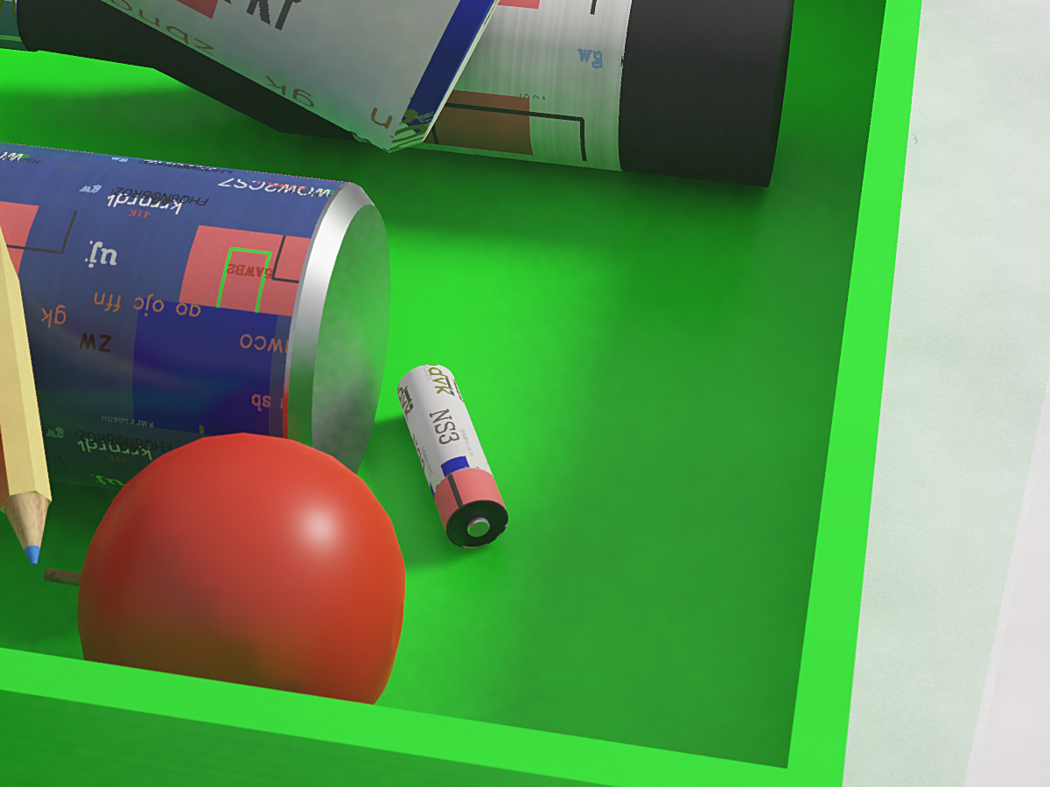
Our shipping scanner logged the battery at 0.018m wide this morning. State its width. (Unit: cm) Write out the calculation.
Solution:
Real size ≈ 1.8 cm (given)
Answer: 1.8 cm
